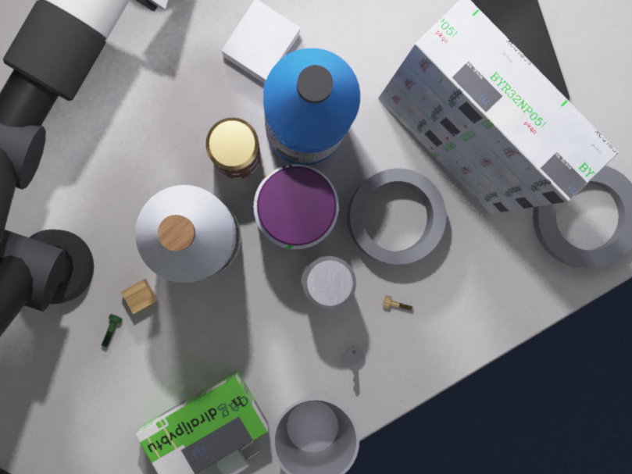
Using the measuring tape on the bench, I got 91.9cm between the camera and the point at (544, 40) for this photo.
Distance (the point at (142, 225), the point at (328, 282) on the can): 16.4cm
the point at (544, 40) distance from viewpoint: 91.9cm
